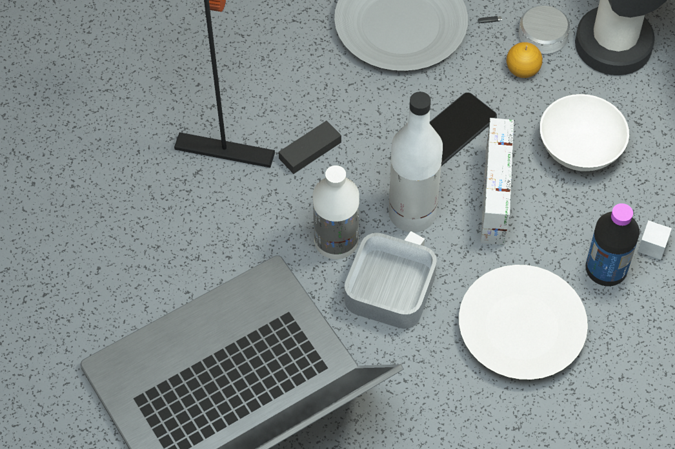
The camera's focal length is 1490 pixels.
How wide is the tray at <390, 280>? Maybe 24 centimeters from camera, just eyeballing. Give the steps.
Depth ~ 224.7 cm
Edge pixels: (350, 268), (429, 292)
Size in pixels = sqrt((429 - 350)**2 + (292 - 268)**2) = 83 px
Actual size = depth * size in pixels / focal length = 224.7 * 83 / 1490 = 12.5 cm
